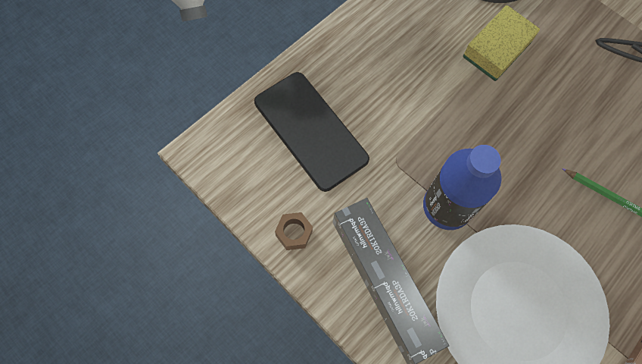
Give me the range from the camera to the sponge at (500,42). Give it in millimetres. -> 744 mm
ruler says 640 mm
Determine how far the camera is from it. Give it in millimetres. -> 640 mm
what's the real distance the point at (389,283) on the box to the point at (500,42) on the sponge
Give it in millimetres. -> 303 mm
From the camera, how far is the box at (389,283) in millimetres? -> 538 mm
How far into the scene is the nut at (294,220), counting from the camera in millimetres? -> 579 mm
